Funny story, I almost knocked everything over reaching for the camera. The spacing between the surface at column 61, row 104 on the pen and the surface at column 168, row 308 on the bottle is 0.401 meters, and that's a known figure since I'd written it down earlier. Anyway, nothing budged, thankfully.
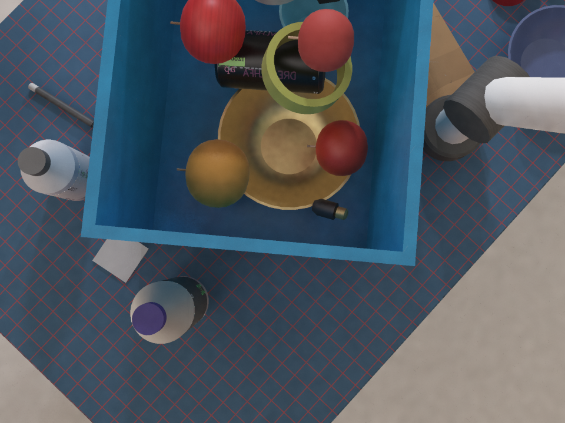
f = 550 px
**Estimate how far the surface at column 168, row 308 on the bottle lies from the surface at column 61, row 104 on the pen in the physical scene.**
I get 0.401 meters.

